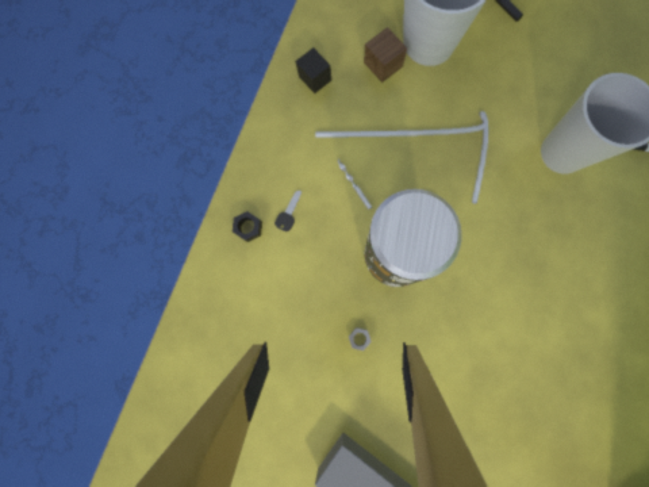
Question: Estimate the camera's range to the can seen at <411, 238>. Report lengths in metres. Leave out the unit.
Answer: 0.259

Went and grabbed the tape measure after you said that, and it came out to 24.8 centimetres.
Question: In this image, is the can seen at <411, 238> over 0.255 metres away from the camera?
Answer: No

